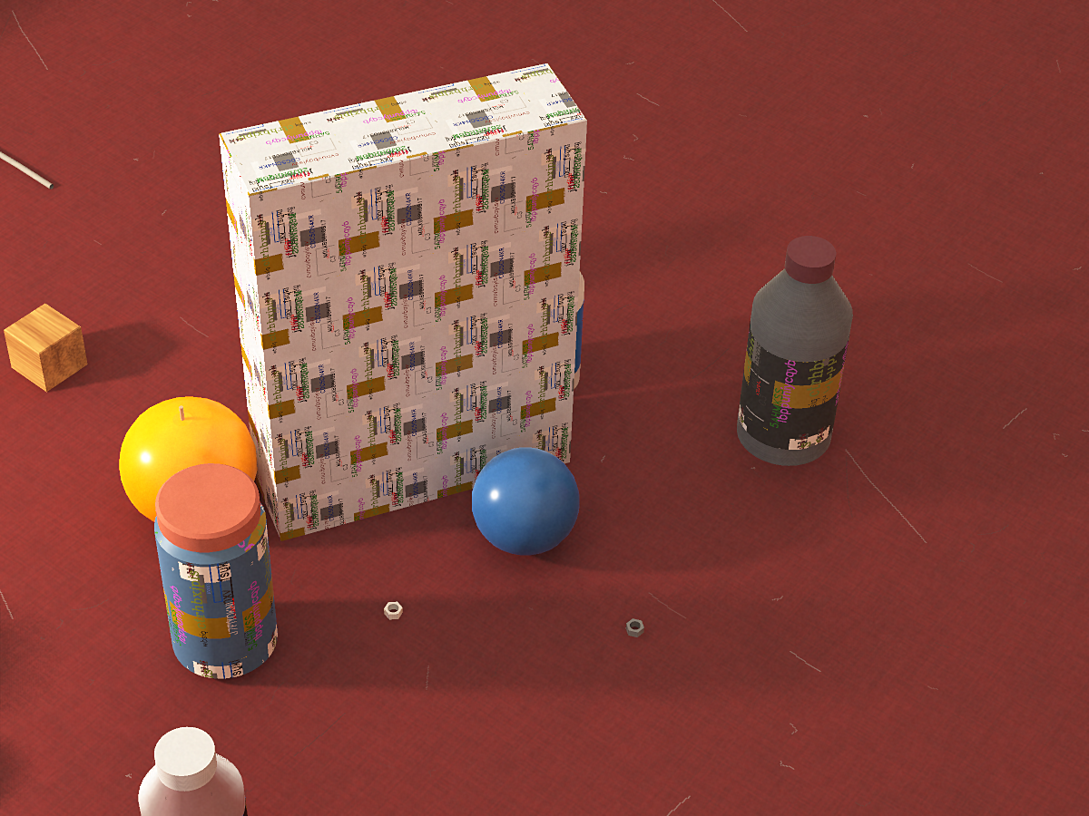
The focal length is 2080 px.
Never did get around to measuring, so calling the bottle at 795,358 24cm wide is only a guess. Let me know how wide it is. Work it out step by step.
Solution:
Distance ≈ 130.2 cm
Opposite edges: (748, 342), (845, 358)
Size in the image = sqrt((845 - 748)^2 + (358 - 342)^2) = 98 px
True size = distance * size in the image / focal length = 130.2 * 98 / 2080 = 6.1 cm
